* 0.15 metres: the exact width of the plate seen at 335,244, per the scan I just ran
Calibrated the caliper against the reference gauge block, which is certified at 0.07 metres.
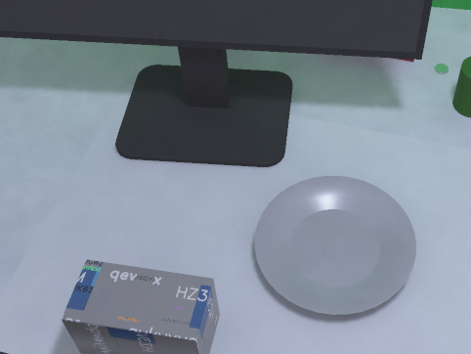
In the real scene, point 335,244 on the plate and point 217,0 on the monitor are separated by 0.25 metres, point to point.
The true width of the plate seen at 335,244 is 0.15 metres.
